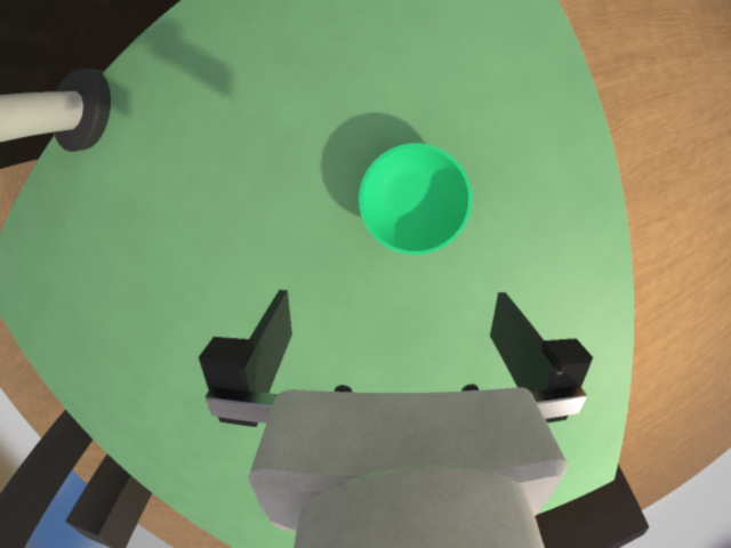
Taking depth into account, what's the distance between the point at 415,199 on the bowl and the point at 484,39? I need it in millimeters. 150
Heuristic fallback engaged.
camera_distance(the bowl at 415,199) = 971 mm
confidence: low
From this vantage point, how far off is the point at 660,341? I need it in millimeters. 1203
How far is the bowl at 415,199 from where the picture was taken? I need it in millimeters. 261
